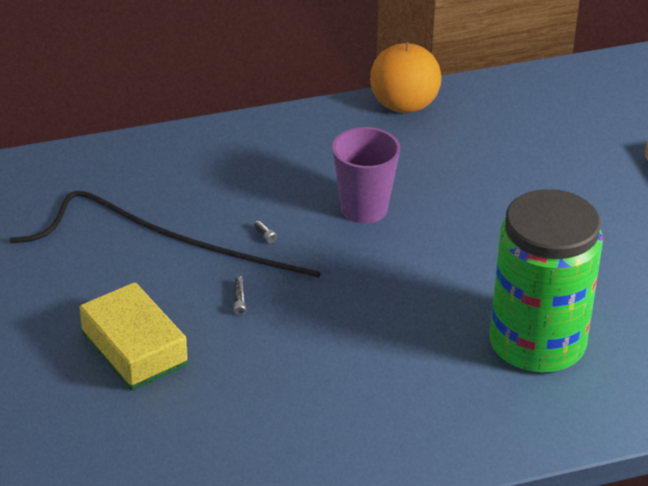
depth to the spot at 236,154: 5.9 feet
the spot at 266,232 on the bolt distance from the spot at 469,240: 0.7 feet
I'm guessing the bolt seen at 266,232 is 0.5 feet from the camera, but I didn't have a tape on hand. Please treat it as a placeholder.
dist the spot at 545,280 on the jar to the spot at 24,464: 1.6 feet
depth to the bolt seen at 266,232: 5.6 feet
